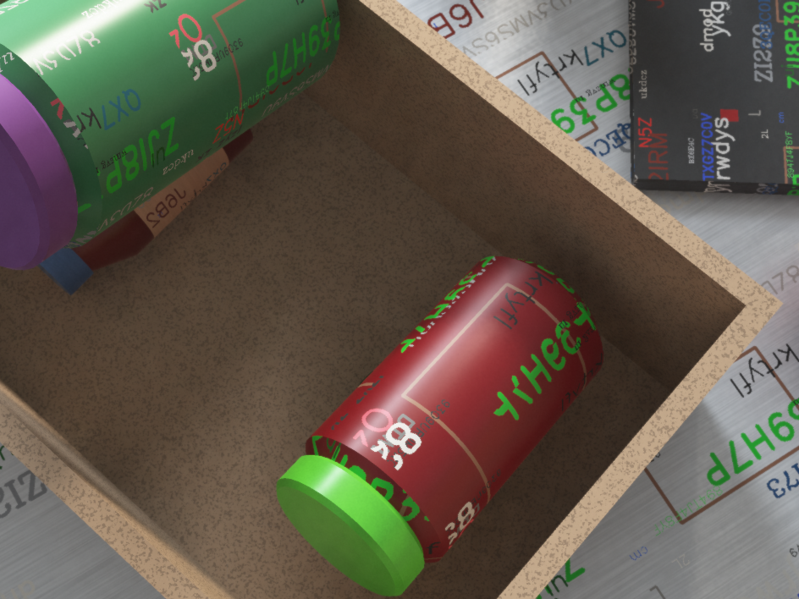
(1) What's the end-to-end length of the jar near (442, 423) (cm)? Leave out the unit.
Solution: 13
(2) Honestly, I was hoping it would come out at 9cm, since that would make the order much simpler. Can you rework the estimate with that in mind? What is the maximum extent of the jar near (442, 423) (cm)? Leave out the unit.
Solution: 13
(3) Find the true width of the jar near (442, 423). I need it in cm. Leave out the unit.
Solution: 6
